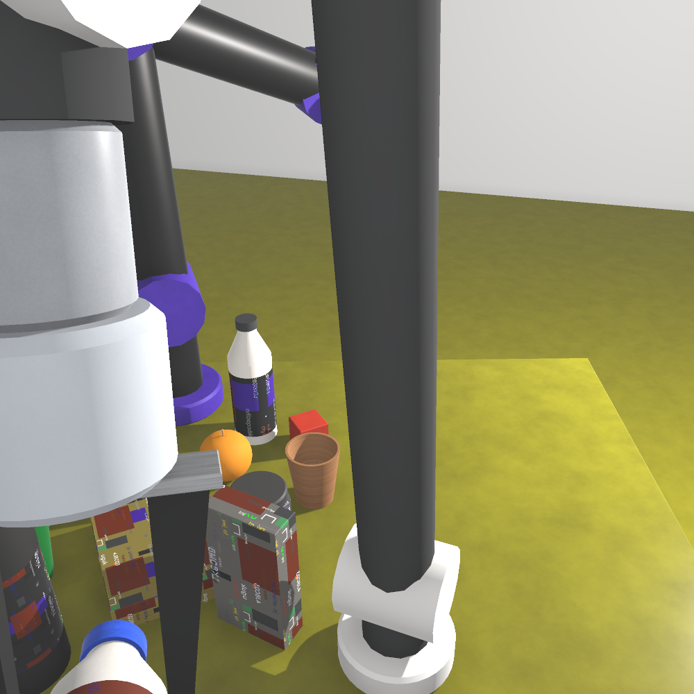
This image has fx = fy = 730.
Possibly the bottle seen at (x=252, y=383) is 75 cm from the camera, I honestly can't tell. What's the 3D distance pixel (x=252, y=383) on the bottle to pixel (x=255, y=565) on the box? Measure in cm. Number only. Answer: 34.1
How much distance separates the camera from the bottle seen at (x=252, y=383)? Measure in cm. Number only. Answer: 101.8
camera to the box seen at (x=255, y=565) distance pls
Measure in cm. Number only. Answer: 72.2
